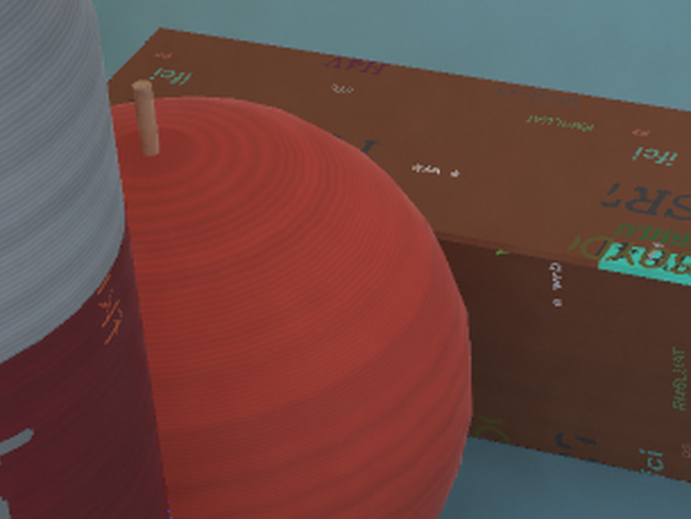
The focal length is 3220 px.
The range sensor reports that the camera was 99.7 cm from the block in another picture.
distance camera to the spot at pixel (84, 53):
31.9 cm
